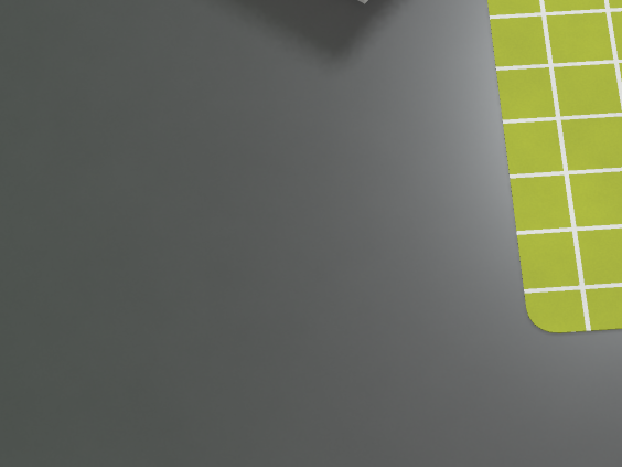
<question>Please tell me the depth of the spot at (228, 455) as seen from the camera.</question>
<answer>786 mm</answer>
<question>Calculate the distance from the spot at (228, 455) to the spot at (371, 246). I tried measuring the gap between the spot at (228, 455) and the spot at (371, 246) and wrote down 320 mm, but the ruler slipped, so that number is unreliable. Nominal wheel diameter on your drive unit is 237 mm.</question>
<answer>96 mm</answer>
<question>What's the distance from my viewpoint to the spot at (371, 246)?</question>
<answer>831 mm</answer>
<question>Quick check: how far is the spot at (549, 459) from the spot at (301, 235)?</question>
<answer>124 mm</answer>
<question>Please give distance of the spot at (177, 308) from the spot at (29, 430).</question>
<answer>67 mm</answer>
